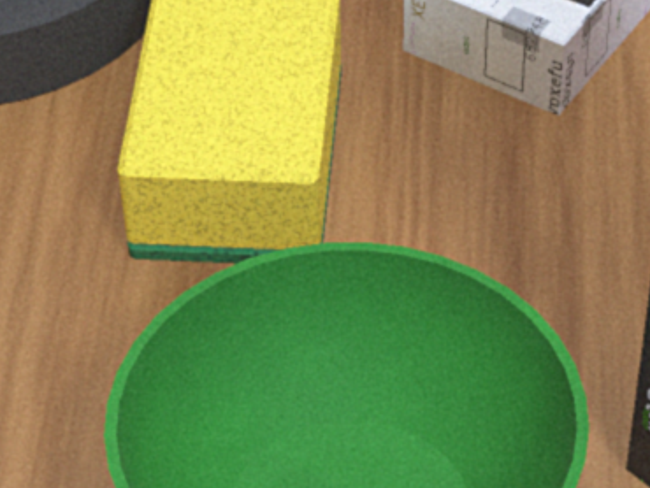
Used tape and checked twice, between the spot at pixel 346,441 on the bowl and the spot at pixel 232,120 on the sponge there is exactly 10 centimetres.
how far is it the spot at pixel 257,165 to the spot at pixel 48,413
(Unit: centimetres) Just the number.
8.8
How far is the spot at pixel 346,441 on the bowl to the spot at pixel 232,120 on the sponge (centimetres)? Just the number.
10
